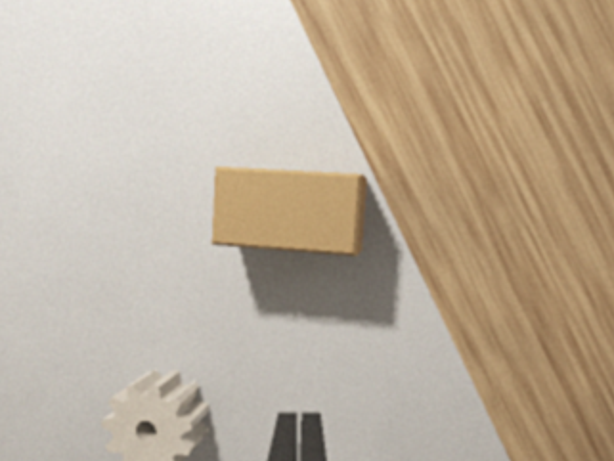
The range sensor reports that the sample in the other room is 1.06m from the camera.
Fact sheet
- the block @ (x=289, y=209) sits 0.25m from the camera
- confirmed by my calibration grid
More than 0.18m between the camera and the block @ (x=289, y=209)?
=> Yes
